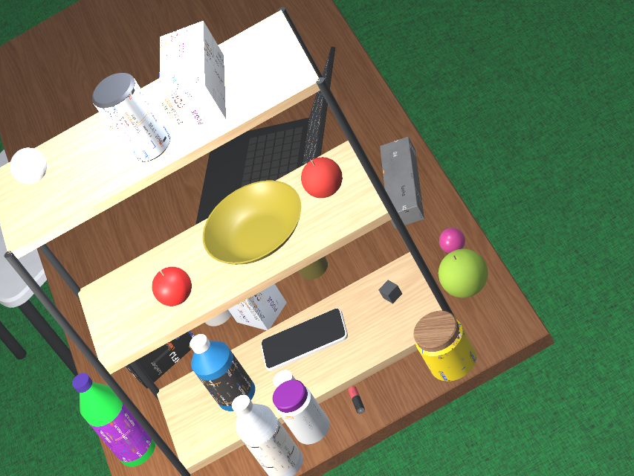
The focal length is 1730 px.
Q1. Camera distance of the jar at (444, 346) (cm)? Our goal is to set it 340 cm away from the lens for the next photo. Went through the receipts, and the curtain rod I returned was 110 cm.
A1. The distance from the camera to the jar at (444, 346) is 269 cm.

